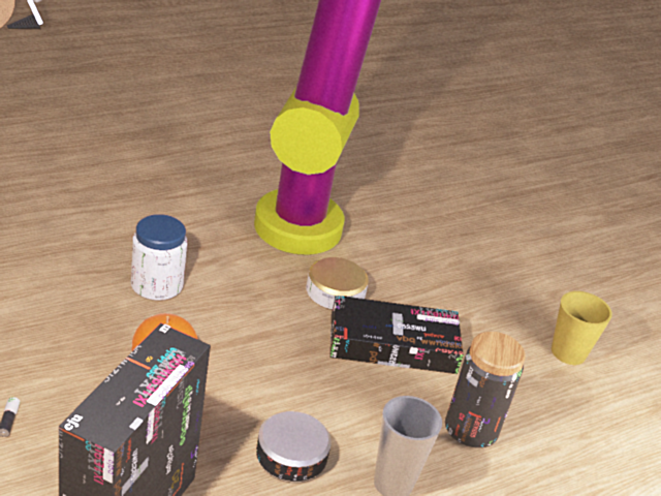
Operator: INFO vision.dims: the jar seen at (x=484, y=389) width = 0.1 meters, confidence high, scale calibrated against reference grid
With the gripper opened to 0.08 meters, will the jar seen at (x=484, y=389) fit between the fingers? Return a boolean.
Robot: False
